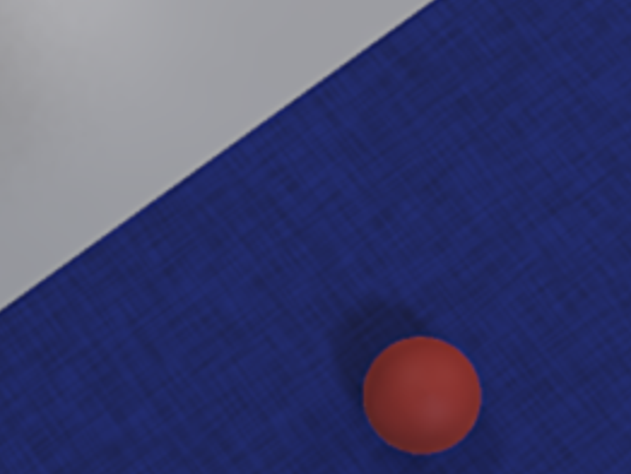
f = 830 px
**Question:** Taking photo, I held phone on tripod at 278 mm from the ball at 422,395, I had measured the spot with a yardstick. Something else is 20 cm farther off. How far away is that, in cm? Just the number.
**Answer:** 47.8

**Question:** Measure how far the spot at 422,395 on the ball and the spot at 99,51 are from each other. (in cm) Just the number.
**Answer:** 19.9

